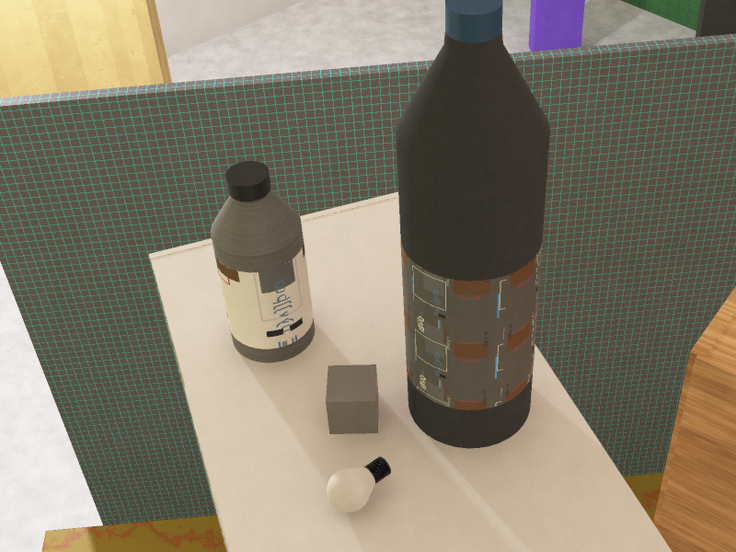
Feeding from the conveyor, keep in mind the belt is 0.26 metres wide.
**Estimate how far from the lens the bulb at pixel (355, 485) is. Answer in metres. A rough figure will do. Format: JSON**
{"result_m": 0.65}

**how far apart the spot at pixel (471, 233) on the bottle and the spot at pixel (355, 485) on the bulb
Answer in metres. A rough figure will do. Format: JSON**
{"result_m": 0.19}

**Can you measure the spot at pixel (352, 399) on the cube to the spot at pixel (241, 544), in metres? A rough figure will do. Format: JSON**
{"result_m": 0.12}

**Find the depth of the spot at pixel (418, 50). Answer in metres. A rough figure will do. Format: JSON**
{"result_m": 4}

